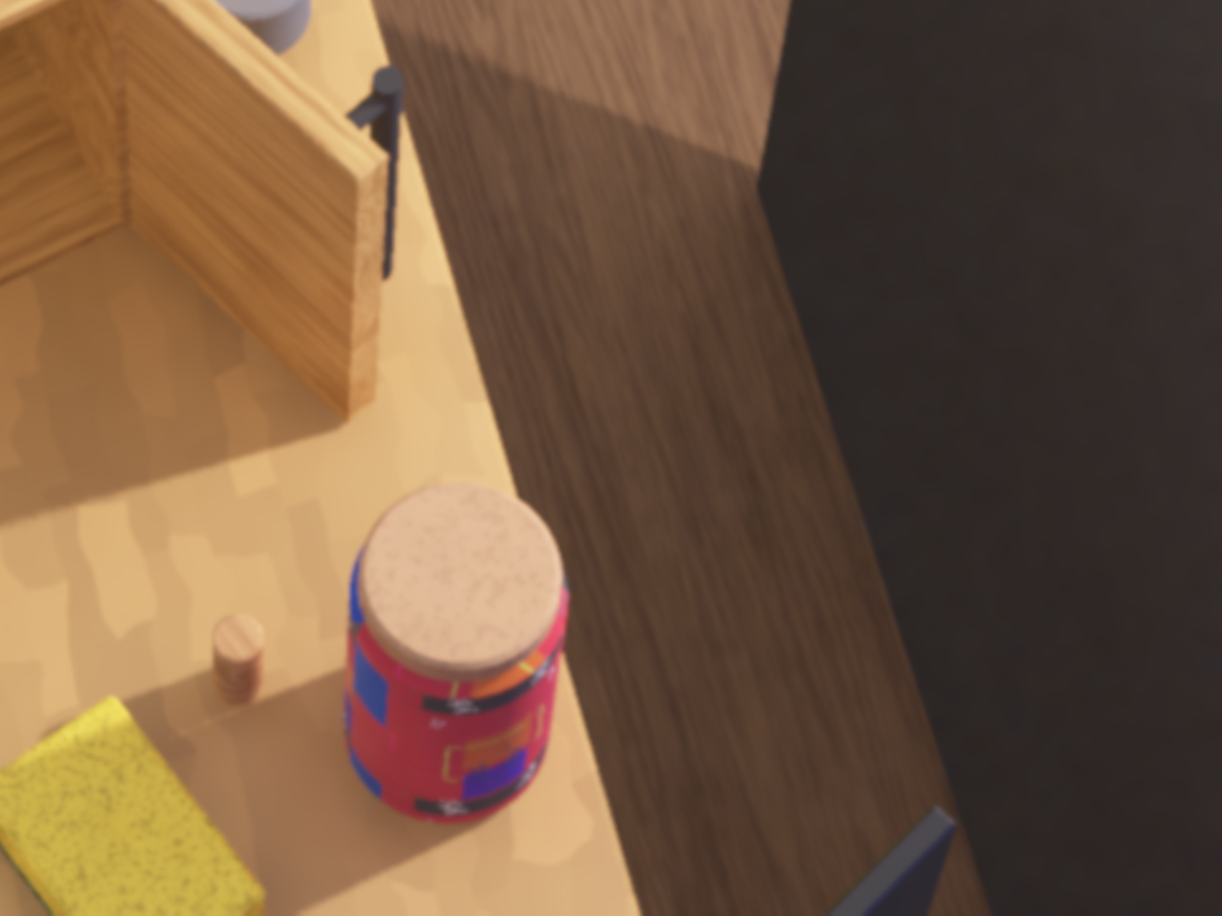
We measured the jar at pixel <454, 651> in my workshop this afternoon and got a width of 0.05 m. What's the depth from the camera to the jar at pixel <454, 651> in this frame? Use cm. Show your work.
Actual size: about 5.0 cm (from the question)
Opposite edges: (348, 645), (557, 660)
Apparent size = sqrt((557 - 348)^2 + (660 - 645)^2) = 210 px
Focal length: about 5800 px
Distance = focal length * actual size / apparent size = 5800 * 5.0 / 210 = 138.1 cm
